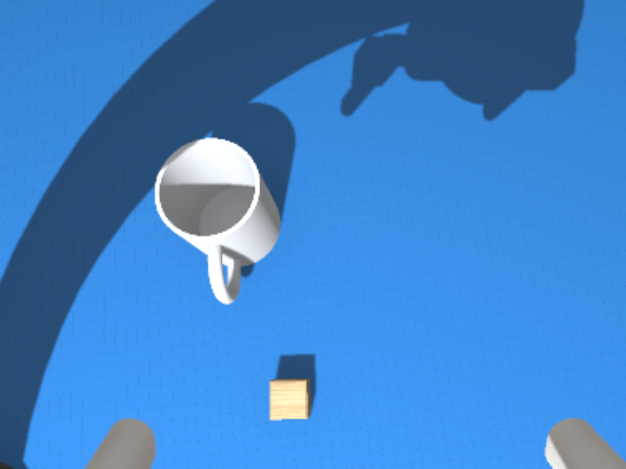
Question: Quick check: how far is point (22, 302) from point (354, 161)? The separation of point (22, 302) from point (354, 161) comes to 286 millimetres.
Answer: 286 millimetres

